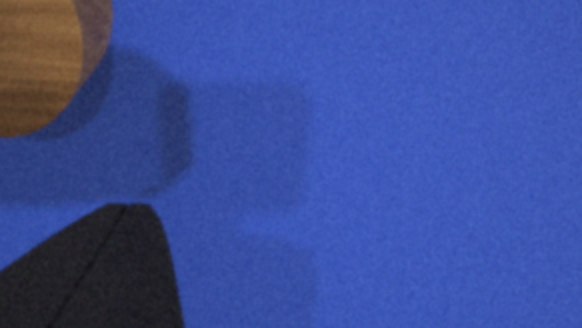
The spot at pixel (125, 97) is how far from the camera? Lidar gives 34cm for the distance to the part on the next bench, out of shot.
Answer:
~12.8cm.
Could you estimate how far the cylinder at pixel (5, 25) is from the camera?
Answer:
~9cm.
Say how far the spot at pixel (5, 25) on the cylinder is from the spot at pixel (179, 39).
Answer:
~4.4cm.
